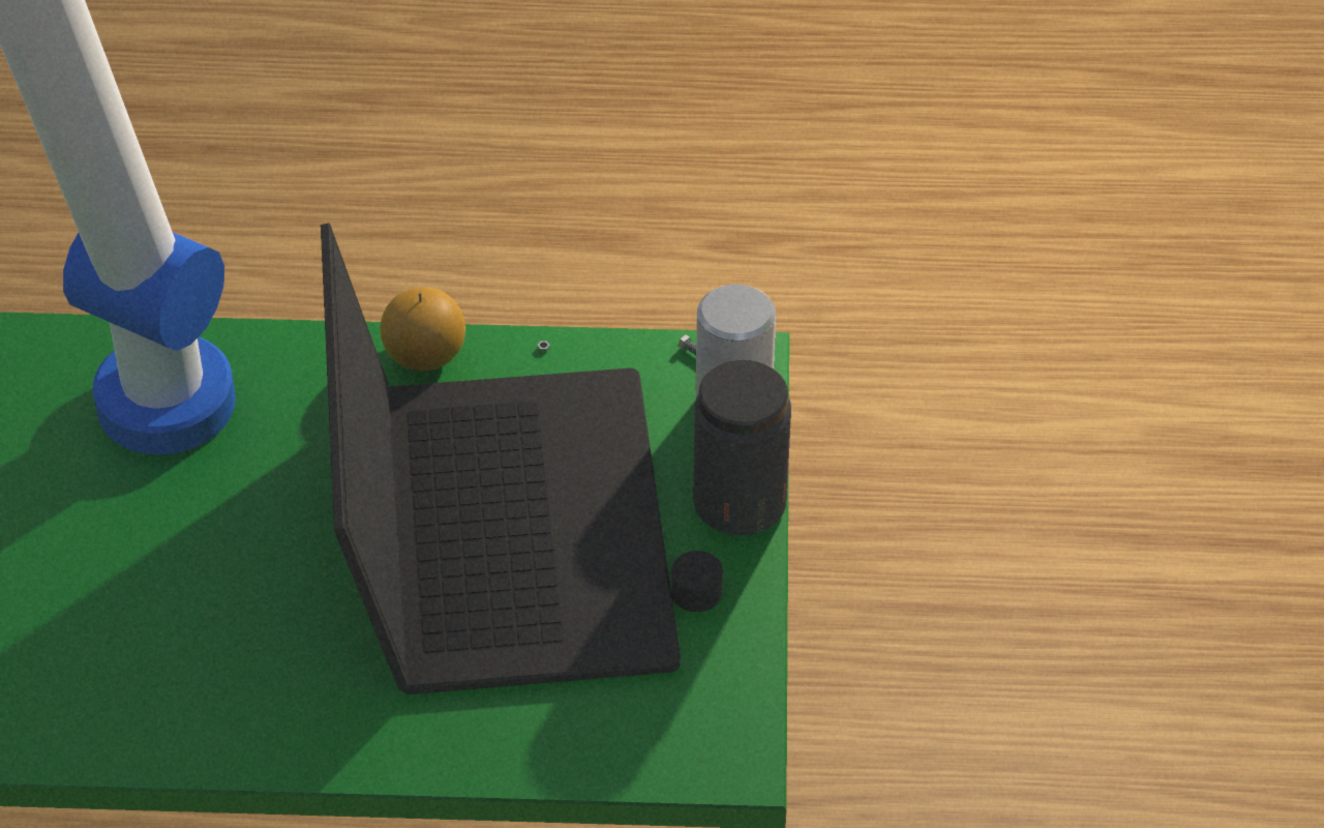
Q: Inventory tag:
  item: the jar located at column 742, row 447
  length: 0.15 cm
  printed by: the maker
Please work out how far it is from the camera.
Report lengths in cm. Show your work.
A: 0.15 cm can't be right, so I'll go by the picture.
Real span ≈ 15.0 cm
Edge pixels: (740, 534), (743, 360)
Span in the image = √((743 − 740)² + (534 − 360)²) = 174 px
Focal length ≈ 2970 px
Distance from the camera = focal length × real span / span in the image = 2970 × 15.0 / 174 = 256.0 cm
